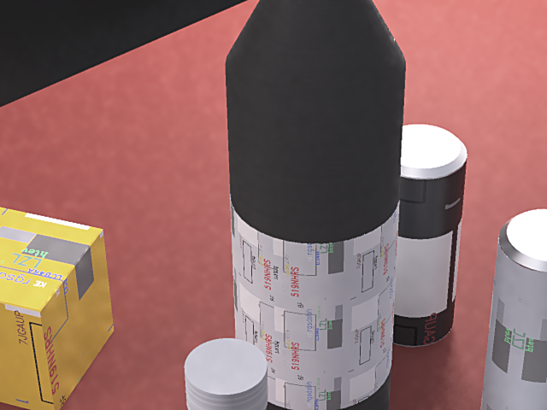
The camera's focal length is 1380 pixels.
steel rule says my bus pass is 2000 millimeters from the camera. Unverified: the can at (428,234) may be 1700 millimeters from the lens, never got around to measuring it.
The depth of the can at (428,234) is 792 millimeters.
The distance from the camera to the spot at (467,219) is 955 millimeters.
